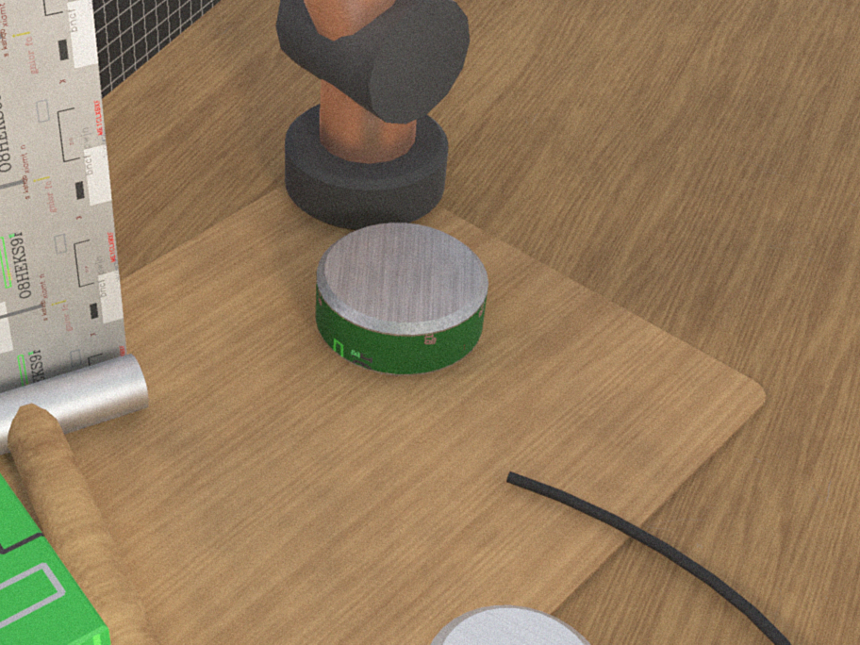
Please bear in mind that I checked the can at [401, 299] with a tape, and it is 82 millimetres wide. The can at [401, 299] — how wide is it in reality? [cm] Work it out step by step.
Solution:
Physical span = 8.2 cm, as given
Answer: 8.2 cm
